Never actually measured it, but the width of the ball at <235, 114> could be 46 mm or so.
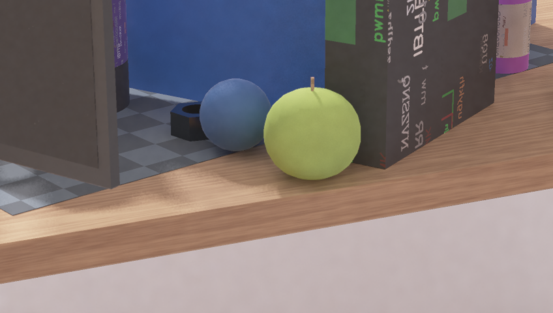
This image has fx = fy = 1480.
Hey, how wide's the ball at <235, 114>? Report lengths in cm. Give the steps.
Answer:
Distance ~ 114.5 cm
Edge pixels: (201, 106), (265, 122)
Size in the image = sqrt((265 - 201)**2 + (122 - 106)**2) = 66 px
Physical size = distance * size in the image / focal length = 114.5 * 66 / 1480 = 5.1 cm
